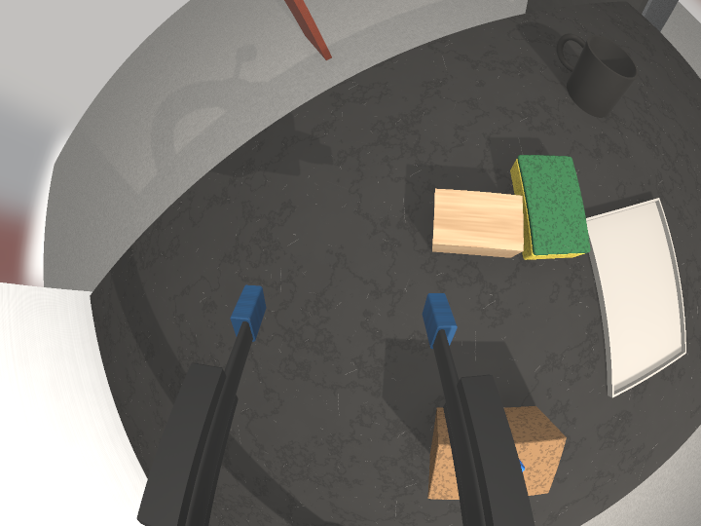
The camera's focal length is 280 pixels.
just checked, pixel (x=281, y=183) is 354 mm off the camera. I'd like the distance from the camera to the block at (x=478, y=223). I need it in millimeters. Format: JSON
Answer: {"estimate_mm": 240}
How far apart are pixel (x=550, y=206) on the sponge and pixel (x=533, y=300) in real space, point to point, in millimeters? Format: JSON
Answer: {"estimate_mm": 100}
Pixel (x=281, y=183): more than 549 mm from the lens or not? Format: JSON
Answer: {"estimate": false}
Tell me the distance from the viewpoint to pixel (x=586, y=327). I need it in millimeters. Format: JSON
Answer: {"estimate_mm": 232}
